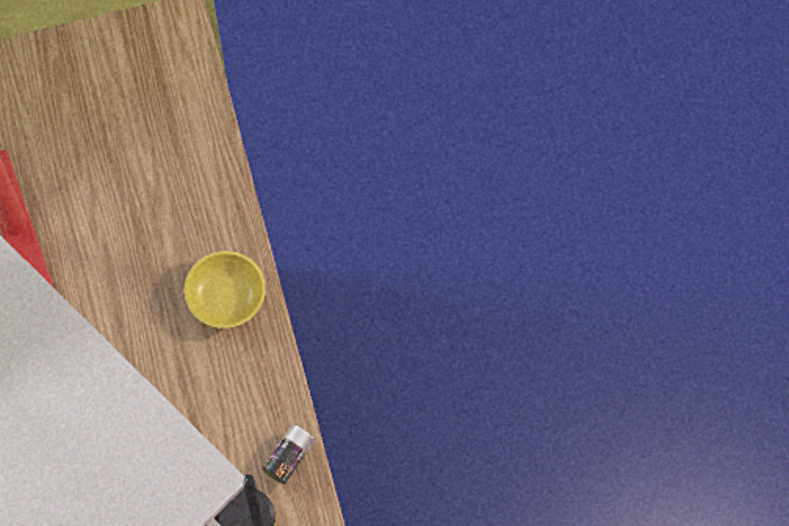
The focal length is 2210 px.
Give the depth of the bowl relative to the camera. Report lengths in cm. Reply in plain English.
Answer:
Approximately 213 centimeters.
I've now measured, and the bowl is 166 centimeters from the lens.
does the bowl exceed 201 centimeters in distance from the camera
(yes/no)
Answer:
no
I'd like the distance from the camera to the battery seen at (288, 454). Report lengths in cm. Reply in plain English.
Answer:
The depth is 159 centimeters.
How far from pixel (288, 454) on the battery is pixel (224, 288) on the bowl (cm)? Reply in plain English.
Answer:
It comes to 14 centimeters.
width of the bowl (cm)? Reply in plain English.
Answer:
6 centimeters wide.
